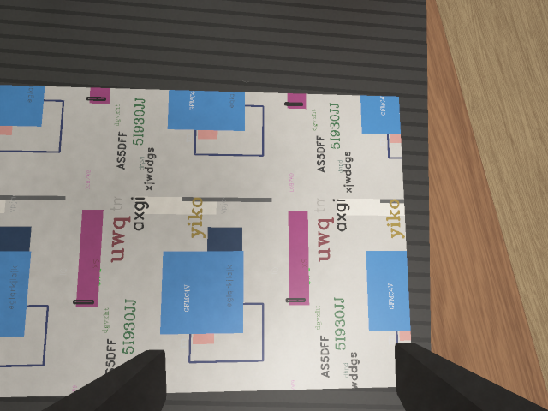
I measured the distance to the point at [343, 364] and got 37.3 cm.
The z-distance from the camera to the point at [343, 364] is 37.3 cm.
